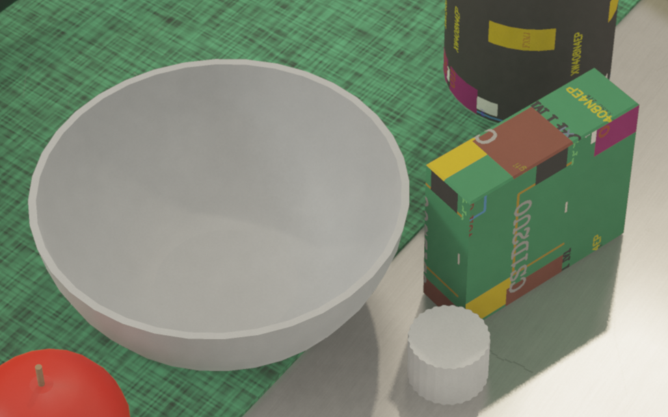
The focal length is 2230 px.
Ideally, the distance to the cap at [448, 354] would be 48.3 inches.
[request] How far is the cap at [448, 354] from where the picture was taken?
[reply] 34 inches
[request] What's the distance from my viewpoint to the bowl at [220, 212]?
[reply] 36.8 inches
